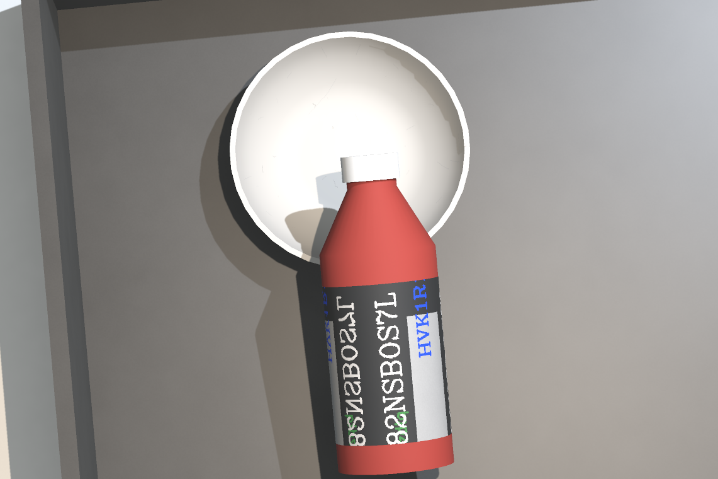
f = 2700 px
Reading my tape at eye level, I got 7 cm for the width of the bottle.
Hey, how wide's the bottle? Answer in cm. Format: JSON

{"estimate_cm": 7}

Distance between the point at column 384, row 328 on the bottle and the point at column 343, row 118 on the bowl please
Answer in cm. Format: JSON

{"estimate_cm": 18}

